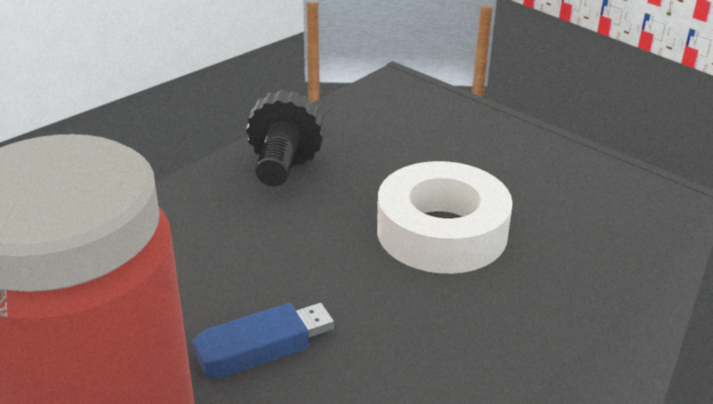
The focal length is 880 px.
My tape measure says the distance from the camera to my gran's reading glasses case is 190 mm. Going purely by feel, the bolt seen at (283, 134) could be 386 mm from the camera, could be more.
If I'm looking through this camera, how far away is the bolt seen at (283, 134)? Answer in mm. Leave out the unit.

421

